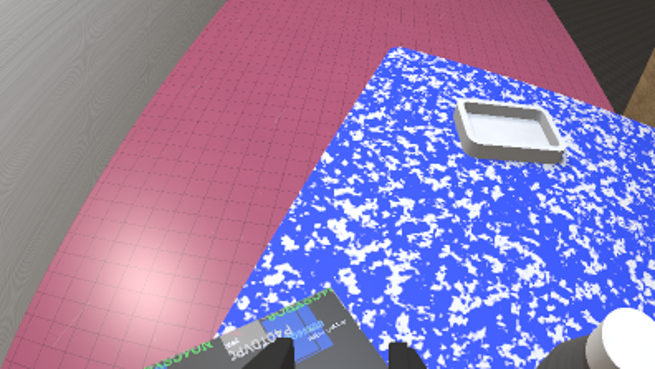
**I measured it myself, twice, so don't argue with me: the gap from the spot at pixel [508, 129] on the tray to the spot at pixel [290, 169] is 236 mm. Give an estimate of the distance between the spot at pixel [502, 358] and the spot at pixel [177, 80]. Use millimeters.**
435 mm.

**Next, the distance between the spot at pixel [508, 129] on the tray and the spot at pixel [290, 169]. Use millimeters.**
236 mm.

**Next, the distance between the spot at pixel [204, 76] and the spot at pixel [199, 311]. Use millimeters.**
301 mm.

